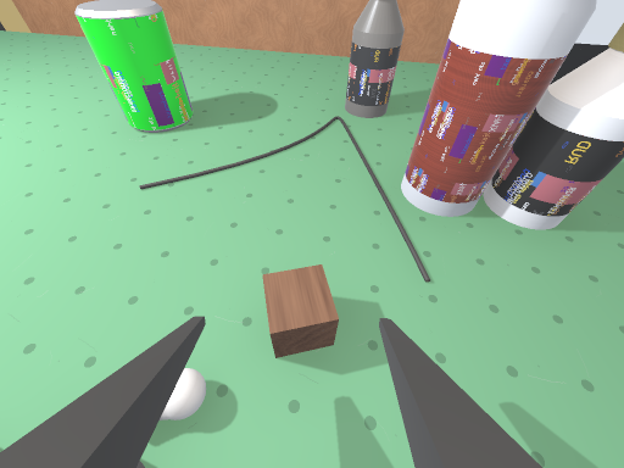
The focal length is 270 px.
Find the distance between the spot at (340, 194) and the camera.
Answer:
about 247 mm
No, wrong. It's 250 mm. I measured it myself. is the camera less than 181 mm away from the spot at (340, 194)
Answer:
no
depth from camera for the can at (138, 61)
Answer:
about 265 mm
